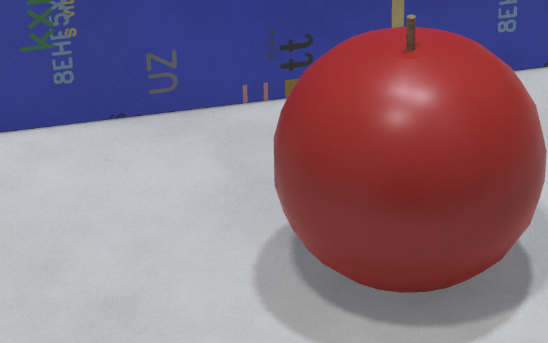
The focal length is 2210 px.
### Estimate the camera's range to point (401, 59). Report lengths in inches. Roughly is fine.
24 in or so.

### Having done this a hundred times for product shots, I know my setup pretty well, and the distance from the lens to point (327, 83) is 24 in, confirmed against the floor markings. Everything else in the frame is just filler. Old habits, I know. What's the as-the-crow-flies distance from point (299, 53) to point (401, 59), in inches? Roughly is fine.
5 in

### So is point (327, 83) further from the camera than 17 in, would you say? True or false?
true

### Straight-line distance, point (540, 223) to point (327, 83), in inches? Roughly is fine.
Straight line: 4 in.

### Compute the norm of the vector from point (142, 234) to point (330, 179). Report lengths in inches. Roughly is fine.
3 in

